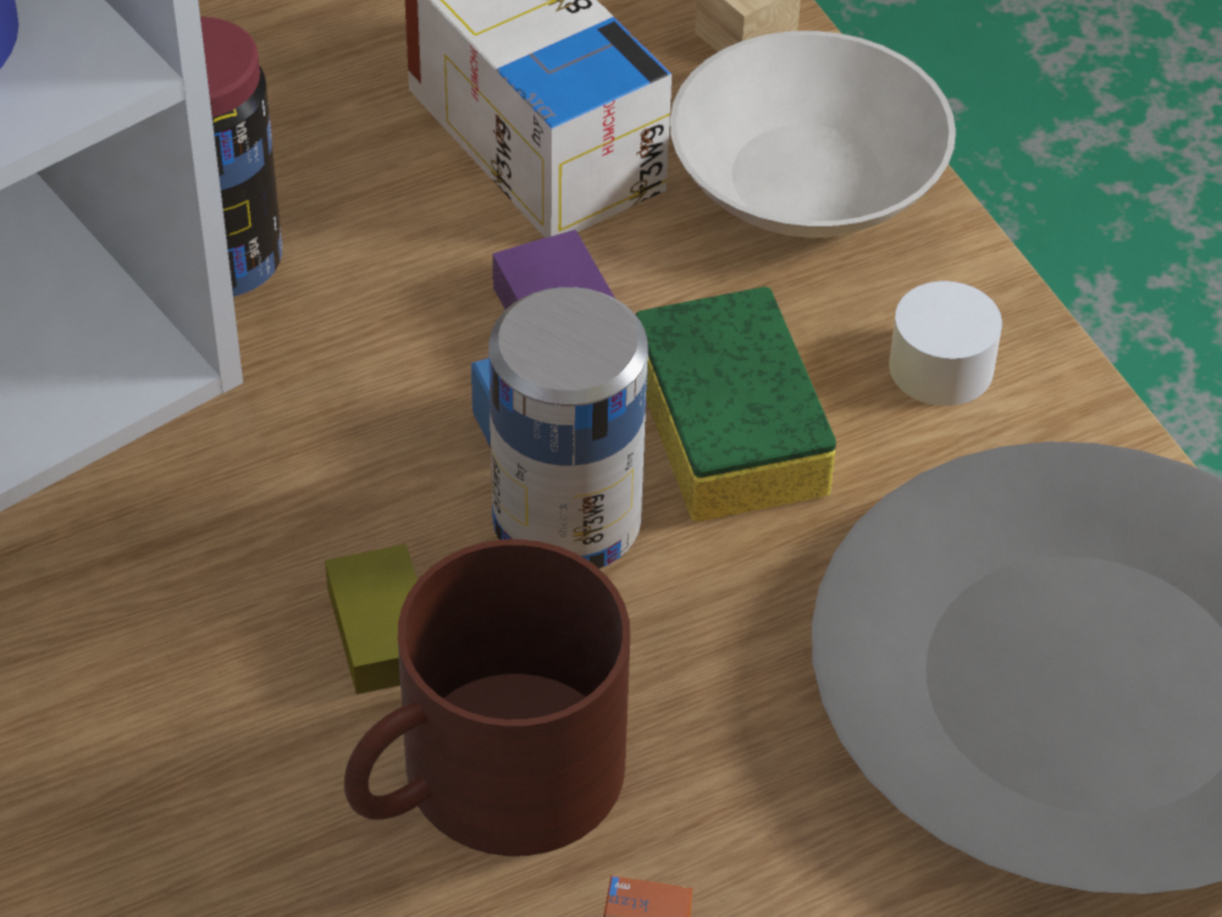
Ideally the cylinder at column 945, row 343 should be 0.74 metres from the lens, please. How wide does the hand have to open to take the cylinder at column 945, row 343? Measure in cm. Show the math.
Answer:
Distance ≈ 131.6 cm
Opposite edges: (892, 336), (996, 350)
Size in pixels = √((996 − 892)² + (350 − 336)²) = 105 px
Focal length ≈ 2910 px
True size = distance × size in pixels ÷ focal length = 131.6 × 105 ÷ 2910 = 4.7 cm
